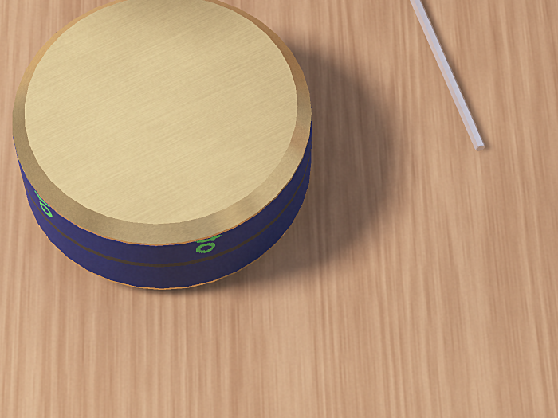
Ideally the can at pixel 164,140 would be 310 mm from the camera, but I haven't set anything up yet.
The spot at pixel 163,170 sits 512 mm from the camera.
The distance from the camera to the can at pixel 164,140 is 517 mm.
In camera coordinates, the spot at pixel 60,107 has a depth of 523 mm.
